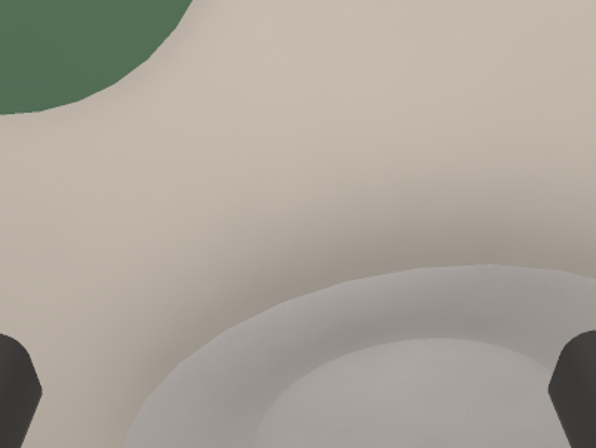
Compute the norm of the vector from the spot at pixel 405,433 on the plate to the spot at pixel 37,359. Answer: 116mm
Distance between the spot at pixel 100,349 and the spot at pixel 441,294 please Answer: 98mm
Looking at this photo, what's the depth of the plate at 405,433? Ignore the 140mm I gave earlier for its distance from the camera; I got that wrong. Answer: 197mm
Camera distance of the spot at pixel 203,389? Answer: 164mm
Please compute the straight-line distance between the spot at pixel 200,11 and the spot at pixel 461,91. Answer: 58mm
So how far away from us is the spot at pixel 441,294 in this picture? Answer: 146mm
